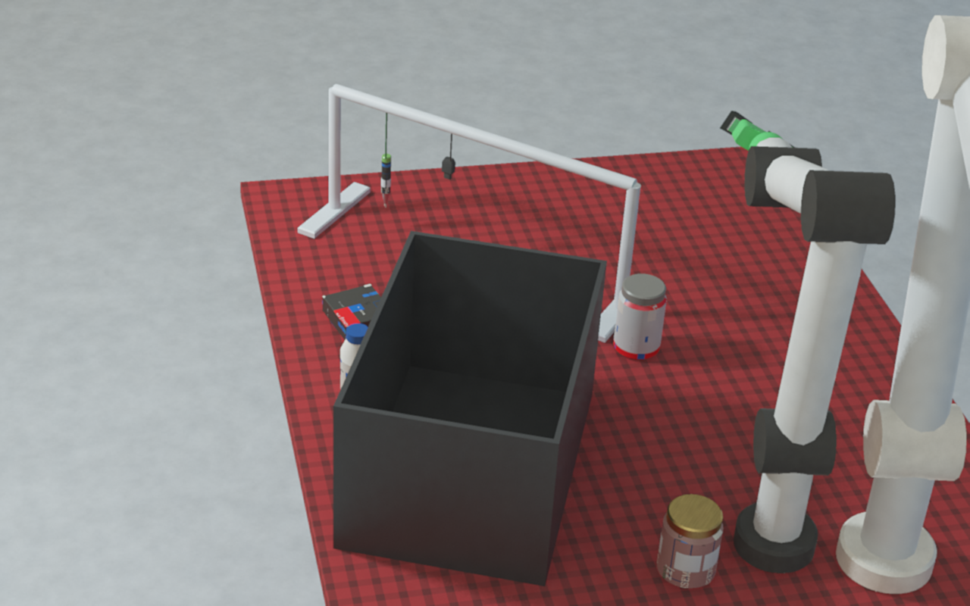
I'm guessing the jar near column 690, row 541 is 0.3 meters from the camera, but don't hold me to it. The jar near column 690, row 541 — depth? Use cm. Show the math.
True span ≈ 11.1 cm
Edge pixels: (682, 587), (698, 495)
Span in the image = √((698 - 682)² + (587 - 495)²) = 93 px
Focal length ≈ 1750 px
Depth = focal length · true span / span in the image = 1750 · 11.1 / 93 = 208.9 cm
